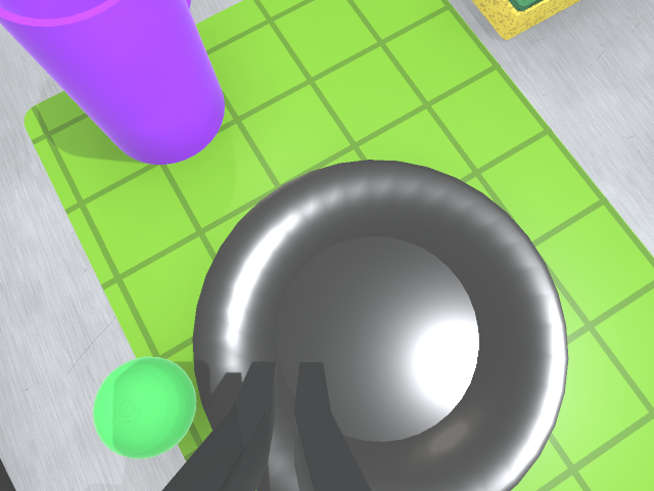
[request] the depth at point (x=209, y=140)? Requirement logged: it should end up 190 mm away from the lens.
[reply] ~272 mm
